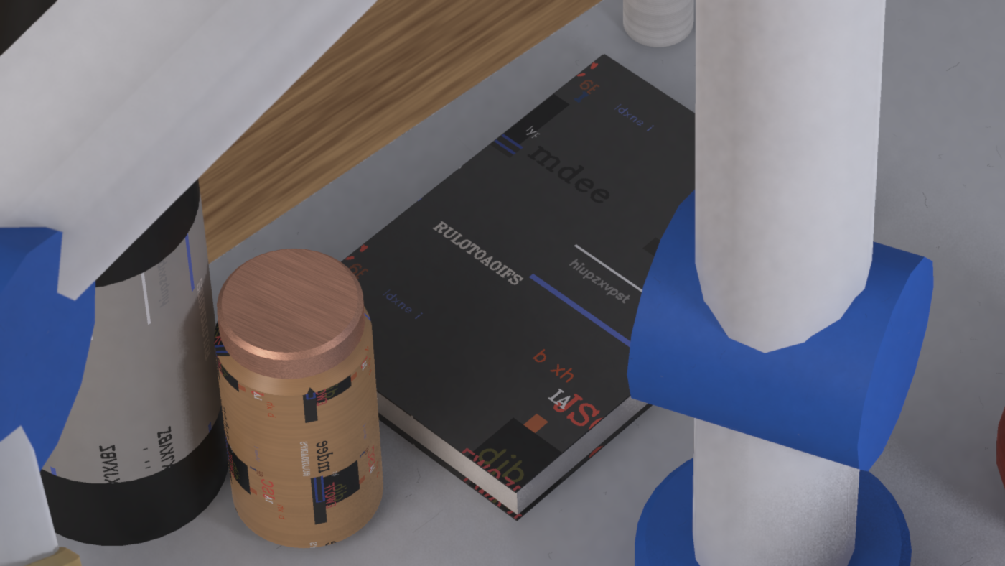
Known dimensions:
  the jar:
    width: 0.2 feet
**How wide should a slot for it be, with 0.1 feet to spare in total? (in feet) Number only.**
0.3

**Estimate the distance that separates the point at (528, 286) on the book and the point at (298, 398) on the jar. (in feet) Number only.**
0.6

